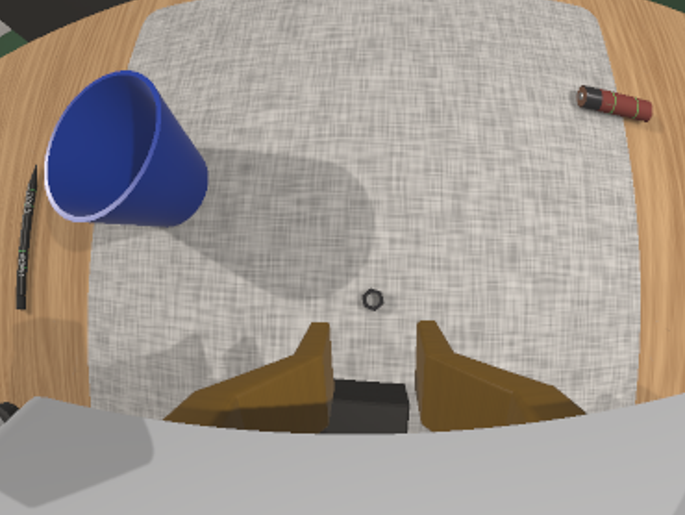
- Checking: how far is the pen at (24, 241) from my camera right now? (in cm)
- About 27.7cm.
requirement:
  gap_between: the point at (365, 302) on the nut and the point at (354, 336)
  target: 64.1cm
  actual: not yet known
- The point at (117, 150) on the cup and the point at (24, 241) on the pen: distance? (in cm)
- I get 15.1cm.
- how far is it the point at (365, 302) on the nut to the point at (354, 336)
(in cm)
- My estimate is 2.4cm.
